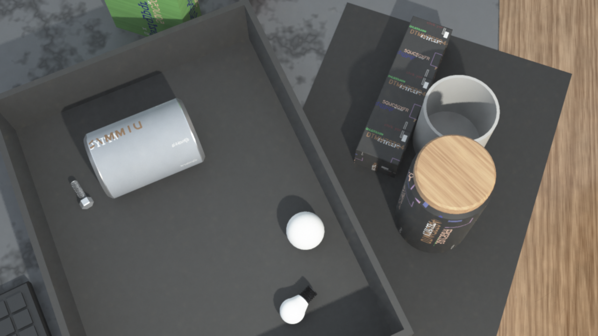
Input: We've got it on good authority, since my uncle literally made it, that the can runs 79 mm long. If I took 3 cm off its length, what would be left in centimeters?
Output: 4.9 cm
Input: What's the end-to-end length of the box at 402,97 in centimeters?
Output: 13.3 cm
